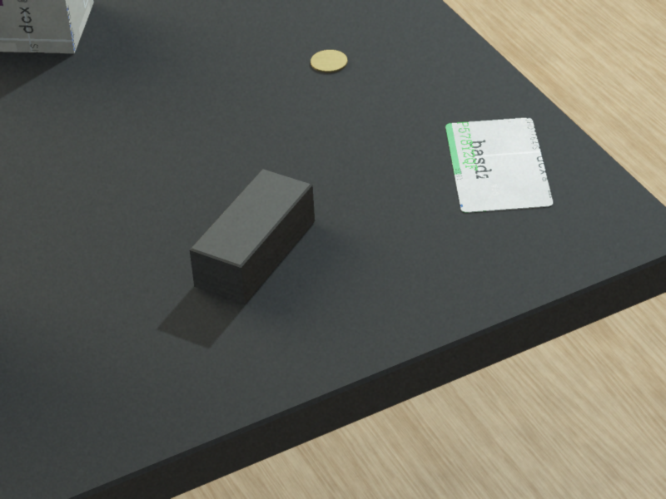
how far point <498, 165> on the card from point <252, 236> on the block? The distance from point <498, 165> on the card to point <252, 236> on the block is 172 mm.
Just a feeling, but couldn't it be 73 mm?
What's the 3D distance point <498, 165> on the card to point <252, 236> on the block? The Euclidean distance from point <498, 165> on the card to point <252, 236> on the block measures 172 mm.
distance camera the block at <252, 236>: The depth of the block at <252, 236> is 971 mm.
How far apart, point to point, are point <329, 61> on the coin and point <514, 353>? Taking depth into account, point <329, 61> on the coin and point <514, 353> are 269 mm apart.
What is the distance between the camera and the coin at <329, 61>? The coin at <329, 61> is at a depth of 1143 mm.
